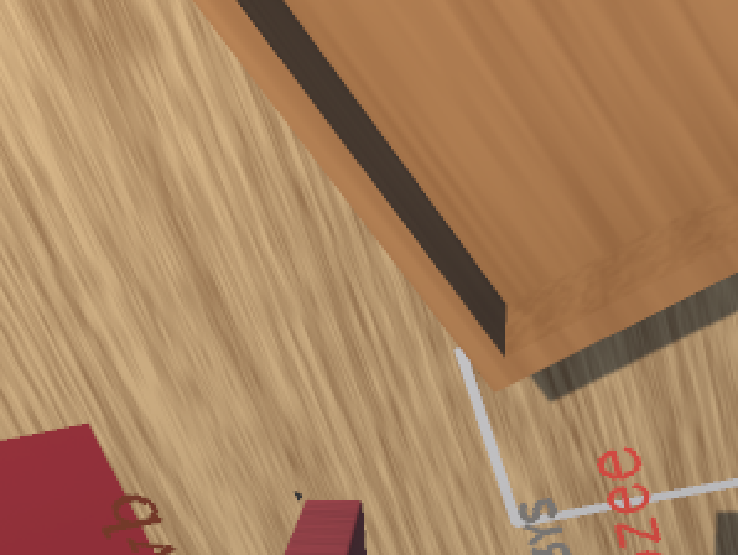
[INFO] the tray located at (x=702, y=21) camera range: 8.9 inches
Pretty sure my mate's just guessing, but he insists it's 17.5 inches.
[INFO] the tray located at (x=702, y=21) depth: 8.9 inches
